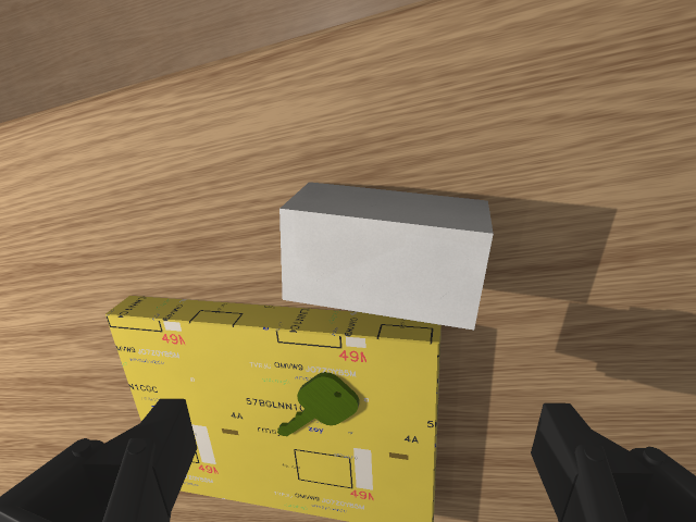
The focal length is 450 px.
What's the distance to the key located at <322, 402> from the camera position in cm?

approximately 23.3 centimetres

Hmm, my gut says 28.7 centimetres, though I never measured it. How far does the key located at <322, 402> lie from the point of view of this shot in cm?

approximately 23.3 centimetres

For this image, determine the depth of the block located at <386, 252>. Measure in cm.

approximately 17.4 centimetres

